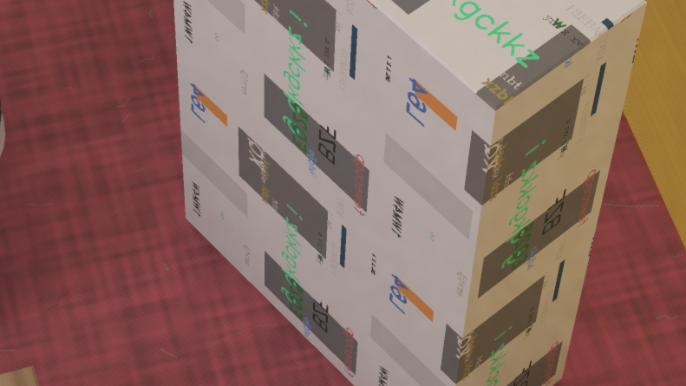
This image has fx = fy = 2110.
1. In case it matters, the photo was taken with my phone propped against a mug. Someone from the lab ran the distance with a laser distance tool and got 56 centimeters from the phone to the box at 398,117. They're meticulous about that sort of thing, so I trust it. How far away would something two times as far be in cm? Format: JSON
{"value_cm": 112}
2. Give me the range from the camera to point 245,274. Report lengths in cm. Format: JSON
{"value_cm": 71.2}
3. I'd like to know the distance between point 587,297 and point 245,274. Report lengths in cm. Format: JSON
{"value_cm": 11.6}
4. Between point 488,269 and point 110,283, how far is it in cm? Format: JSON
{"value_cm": 17.5}
